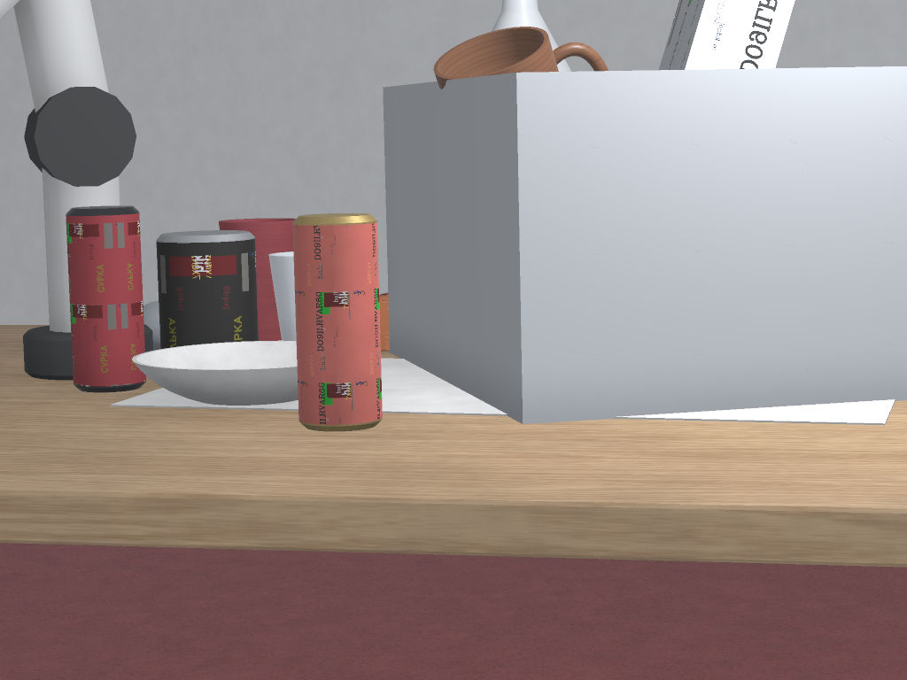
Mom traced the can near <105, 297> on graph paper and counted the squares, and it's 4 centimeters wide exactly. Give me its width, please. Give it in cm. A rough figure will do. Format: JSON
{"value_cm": 4}
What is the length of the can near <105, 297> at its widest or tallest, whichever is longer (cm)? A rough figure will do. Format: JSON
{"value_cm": 10}
